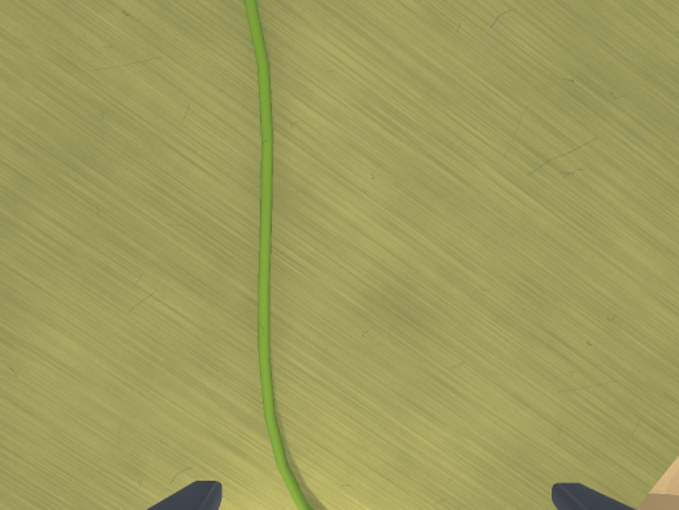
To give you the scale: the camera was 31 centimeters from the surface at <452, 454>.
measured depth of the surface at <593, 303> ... 30.1 centimeters
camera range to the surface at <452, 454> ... 31 centimeters
